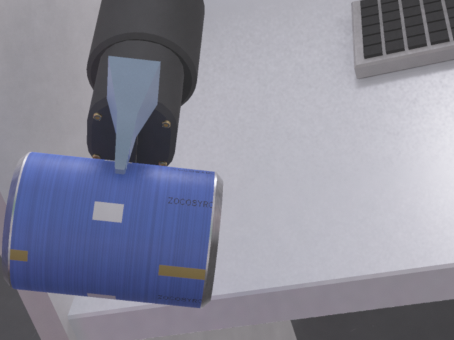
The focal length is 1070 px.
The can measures 66mm across.
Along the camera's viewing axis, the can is 546mm out.
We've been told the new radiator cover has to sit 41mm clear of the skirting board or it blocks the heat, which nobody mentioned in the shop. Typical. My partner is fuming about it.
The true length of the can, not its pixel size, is 110mm.
